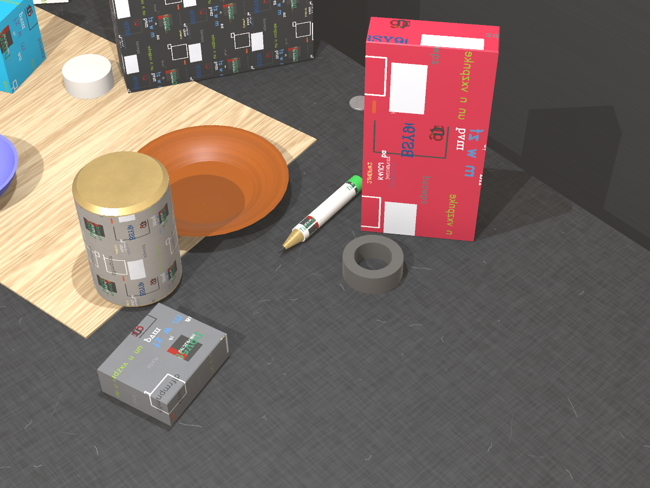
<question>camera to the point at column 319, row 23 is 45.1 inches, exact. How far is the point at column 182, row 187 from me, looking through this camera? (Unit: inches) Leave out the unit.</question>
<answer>28</answer>
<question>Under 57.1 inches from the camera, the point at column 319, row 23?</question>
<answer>yep</answer>
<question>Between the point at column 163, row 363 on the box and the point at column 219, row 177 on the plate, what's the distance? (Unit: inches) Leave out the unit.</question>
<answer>6.9</answer>
